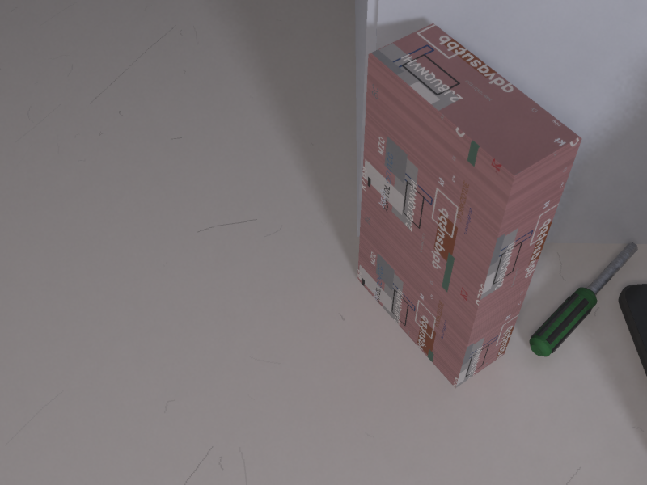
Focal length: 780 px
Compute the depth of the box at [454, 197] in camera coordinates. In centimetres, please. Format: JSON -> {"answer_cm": 33.5}
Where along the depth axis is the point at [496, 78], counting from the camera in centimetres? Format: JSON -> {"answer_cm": 32.7}
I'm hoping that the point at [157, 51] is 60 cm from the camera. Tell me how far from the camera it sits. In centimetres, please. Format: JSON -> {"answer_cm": 61.1}
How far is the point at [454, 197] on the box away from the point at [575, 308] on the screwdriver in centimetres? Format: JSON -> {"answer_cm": 15.3}
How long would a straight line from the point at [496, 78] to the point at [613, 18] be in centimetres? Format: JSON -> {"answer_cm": 7.6}
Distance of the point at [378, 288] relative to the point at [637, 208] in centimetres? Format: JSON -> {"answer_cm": 16.3}
